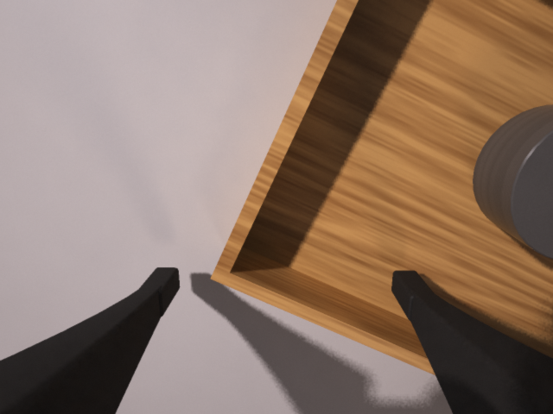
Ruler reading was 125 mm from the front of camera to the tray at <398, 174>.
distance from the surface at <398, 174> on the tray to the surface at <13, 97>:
139 mm
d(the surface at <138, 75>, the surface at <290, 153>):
58 mm
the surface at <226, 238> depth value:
139 mm
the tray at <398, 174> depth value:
125 mm
